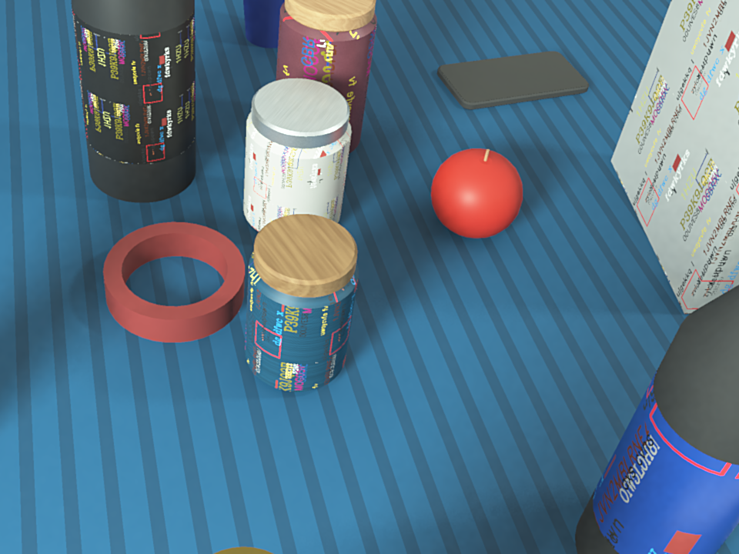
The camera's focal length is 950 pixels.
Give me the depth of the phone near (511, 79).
Approx. 95.8 cm
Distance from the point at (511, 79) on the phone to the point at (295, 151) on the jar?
Approx. 34.6 cm
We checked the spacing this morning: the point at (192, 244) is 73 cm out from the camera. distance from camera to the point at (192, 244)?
73 cm
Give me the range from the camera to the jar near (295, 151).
Approx. 69.9 cm
